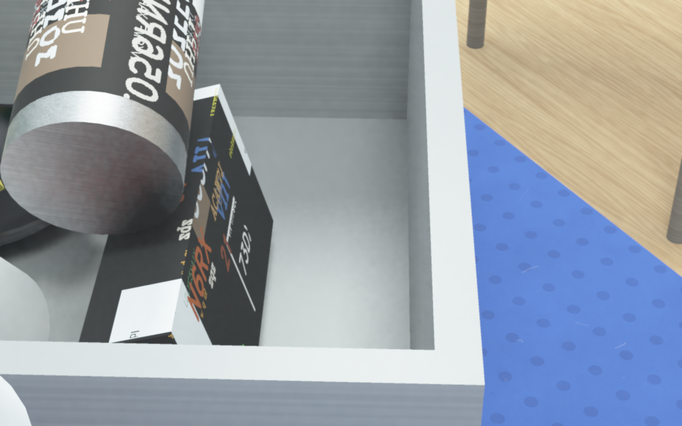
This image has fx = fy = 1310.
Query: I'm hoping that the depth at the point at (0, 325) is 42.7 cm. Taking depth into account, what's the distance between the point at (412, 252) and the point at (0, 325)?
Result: 20.4 cm
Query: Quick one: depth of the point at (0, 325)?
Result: 50.2 cm
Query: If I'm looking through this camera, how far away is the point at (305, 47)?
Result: 75 cm
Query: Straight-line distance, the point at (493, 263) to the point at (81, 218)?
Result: 24 cm
